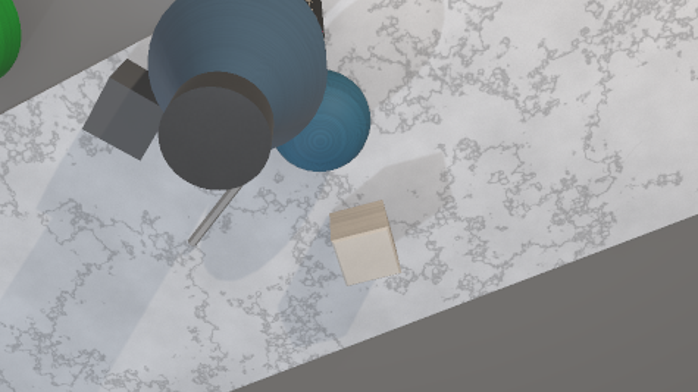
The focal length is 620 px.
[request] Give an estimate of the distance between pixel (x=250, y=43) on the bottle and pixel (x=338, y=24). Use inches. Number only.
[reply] 6.7
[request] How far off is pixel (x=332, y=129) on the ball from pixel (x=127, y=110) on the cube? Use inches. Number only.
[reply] 4.4
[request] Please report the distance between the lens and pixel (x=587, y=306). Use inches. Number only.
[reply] 17.8
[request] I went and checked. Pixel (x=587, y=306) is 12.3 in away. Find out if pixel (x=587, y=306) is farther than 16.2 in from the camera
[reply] no
